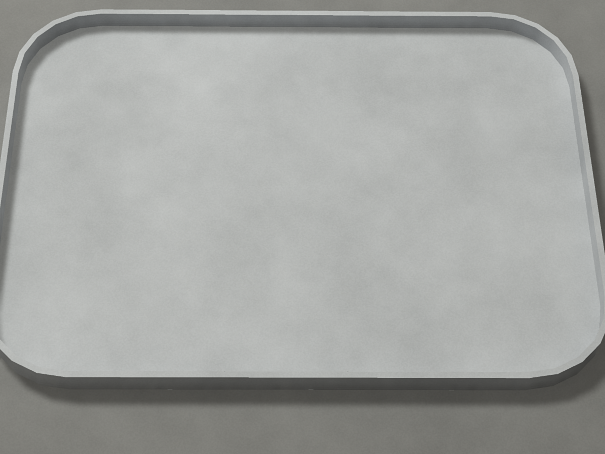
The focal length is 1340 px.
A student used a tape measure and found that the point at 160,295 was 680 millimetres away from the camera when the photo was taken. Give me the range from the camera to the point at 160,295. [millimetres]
680 millimetres

